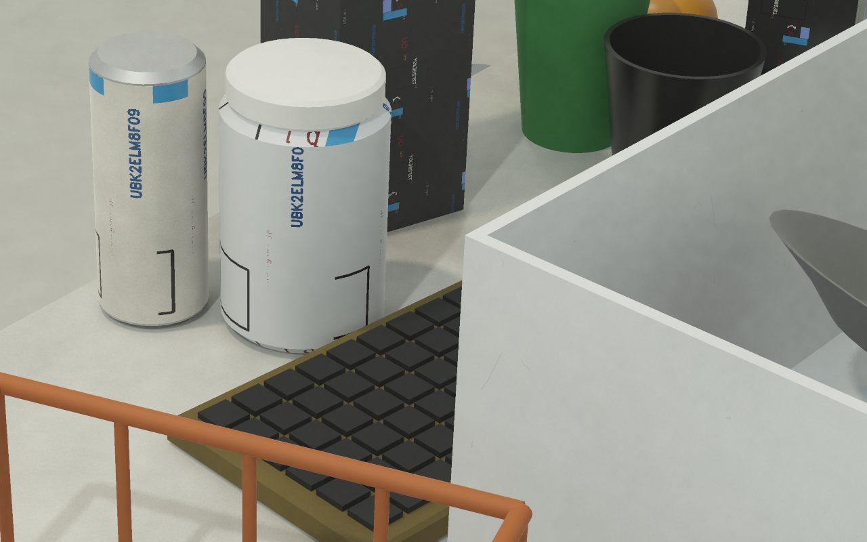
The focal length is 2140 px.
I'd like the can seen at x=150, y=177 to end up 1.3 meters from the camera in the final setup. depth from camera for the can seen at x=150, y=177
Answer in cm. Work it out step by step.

Physical size: about 14.0 cm
Opposite edges: (147, 32), (150, 328)
Size in the image = sqrt((150 - 147)^2 + (328 - 32)^2) = 296 px
Depth = focal length * physical size / size in the image = 2140 * 14.0 / 296 = 101.2 cm
